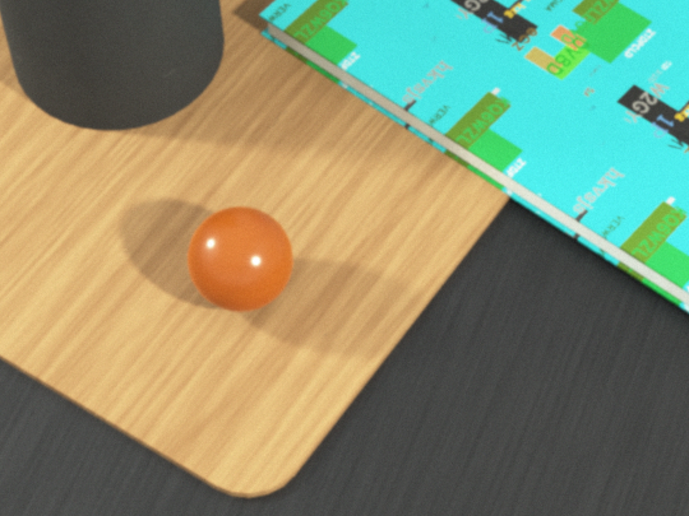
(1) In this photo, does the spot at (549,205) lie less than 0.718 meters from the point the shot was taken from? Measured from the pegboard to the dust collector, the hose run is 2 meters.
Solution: Yep
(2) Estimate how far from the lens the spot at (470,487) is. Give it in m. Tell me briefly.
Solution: Its depth is about 0.58 meters.
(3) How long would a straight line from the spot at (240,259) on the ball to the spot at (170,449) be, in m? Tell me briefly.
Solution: Around 0.057 meters, point to point.
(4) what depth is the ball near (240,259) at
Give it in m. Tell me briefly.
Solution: Estimated at 0.589 meters.
